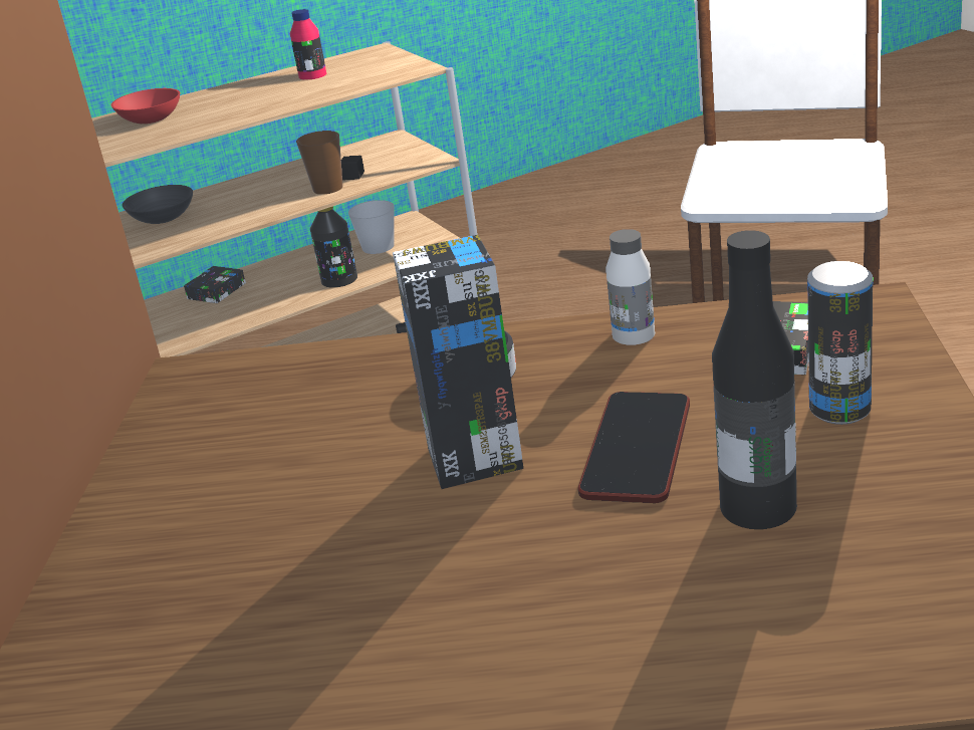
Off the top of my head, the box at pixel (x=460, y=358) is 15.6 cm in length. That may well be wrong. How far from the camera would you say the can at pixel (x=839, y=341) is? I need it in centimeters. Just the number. 101.9
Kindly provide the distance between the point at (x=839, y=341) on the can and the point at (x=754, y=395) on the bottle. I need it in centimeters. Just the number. 15.8
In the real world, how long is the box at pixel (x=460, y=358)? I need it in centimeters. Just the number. 20.2
